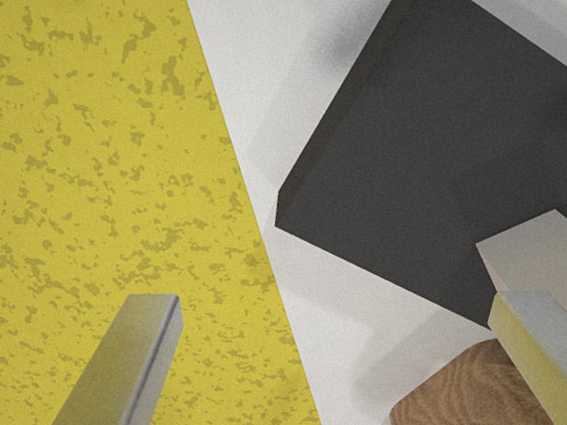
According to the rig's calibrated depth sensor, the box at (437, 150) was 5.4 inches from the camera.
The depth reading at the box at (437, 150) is 5.4 inches.
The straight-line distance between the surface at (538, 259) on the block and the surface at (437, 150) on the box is 2 inches.
